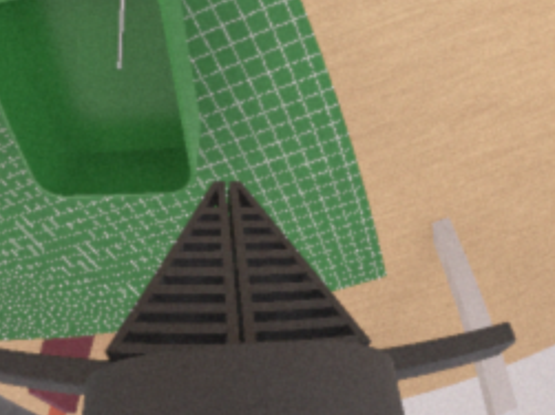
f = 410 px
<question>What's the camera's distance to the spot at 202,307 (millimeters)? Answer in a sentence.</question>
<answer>The depth is 79 millimetres.</answer>
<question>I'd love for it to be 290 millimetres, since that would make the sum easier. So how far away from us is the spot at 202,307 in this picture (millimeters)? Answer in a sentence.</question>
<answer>That's 79 millimetres.</answer>
